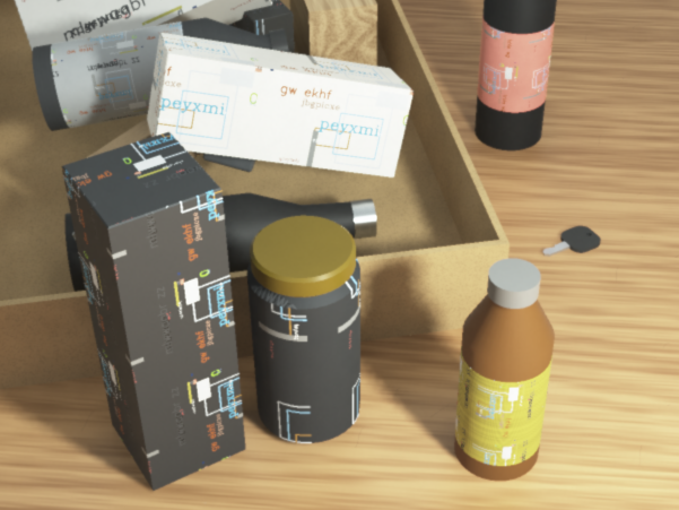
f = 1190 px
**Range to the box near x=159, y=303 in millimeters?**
674 millimeters

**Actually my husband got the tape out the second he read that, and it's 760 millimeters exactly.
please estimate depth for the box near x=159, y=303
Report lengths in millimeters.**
760 millimeters

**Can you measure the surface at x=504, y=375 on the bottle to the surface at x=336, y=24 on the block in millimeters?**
546 millimeters

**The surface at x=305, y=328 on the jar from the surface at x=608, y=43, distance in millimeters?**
694 millimeters

